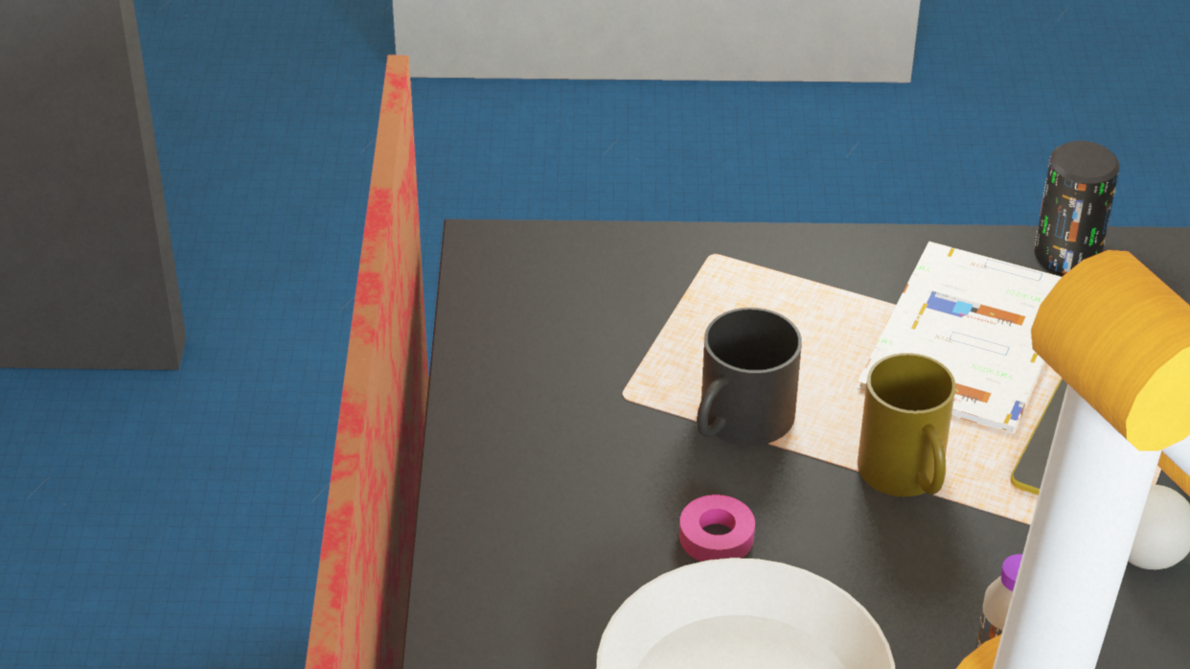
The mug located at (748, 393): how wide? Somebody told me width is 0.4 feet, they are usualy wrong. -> Just about 0.3 feet.
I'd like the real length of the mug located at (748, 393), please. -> I make the mug located at (748, 393) about 0.4 feet.
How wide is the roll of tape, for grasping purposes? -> Something like 0.2 feet.
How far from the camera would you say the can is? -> The can sits about 7.2 feet away.
